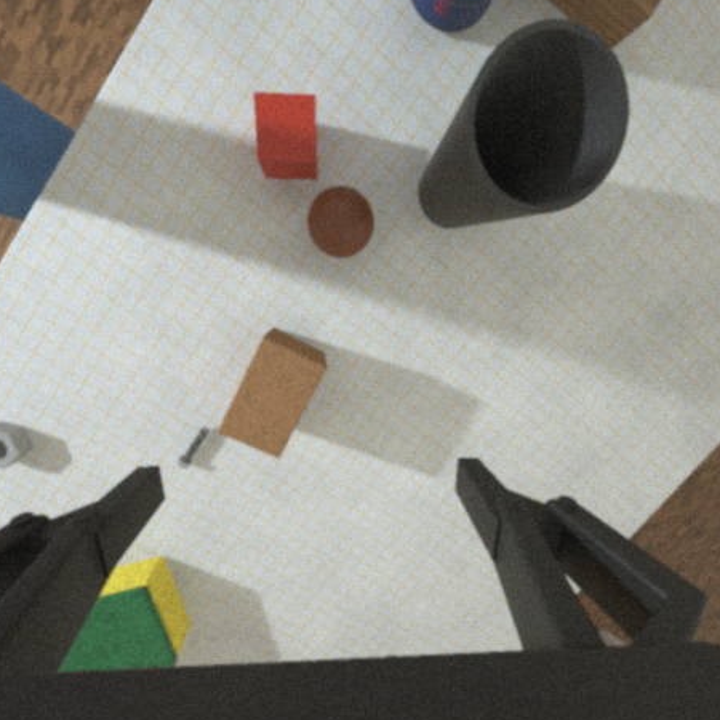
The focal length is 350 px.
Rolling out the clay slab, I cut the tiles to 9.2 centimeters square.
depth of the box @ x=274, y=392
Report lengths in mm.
Around 197 millimetres.
